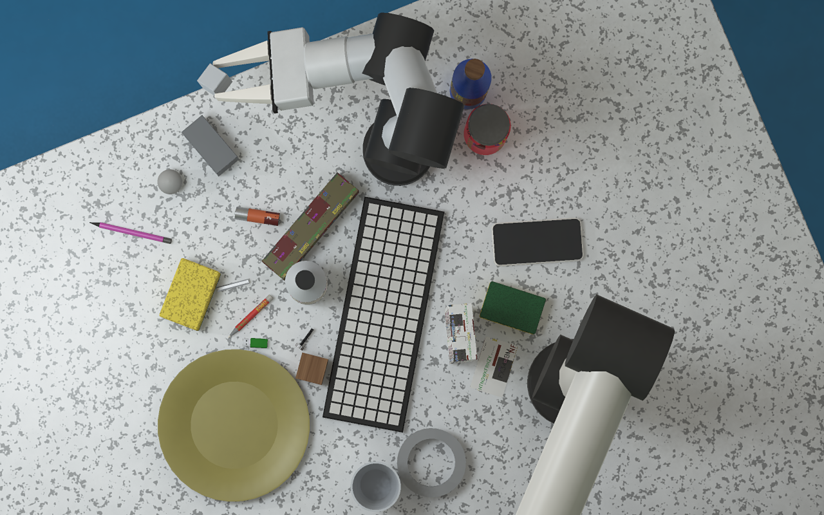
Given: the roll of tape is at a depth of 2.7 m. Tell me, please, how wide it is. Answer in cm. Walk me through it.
Distance from the camera ≈ 270.0 cm (your figure)
Endpoints: (401, 477), (462, 447)
Span in the image = sqrt((462 - 401)^2 + (477 - 447)^2) = 68 px
Focal length ≈ 2180 px
Actual span = distance from the camera * span in the image / focal length = 270.0 * 68 / 2180 = 8.4 cm
